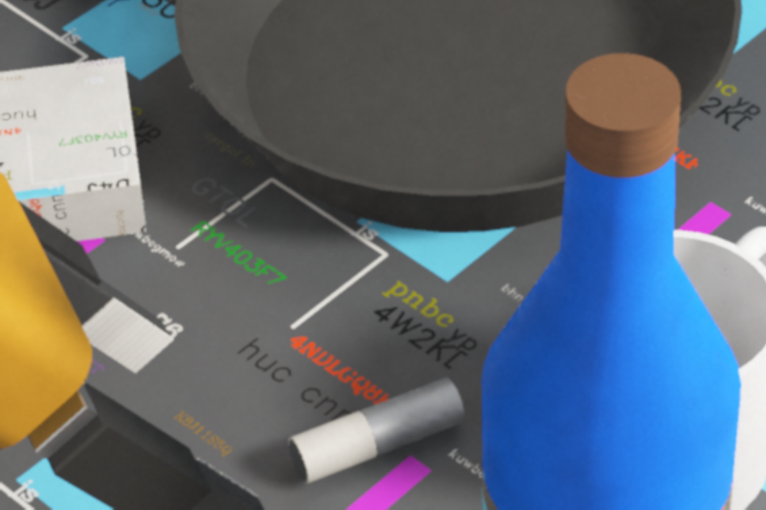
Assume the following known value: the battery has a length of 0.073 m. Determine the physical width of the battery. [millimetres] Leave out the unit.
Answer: 20
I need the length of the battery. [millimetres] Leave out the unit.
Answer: 73
